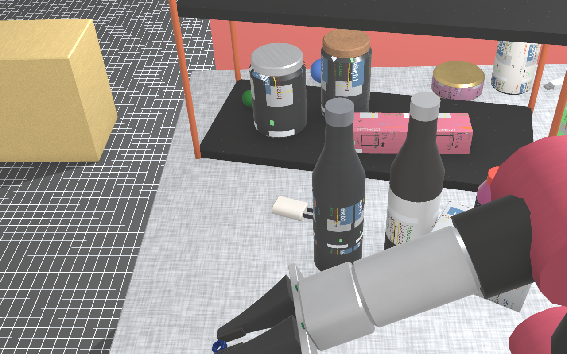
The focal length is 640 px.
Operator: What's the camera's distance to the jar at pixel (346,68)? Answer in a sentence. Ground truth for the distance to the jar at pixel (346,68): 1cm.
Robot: About 93cm, going by the photo. Is 1cm a typo?
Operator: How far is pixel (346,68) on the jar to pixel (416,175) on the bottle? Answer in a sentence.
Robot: They're about 29cm apart.
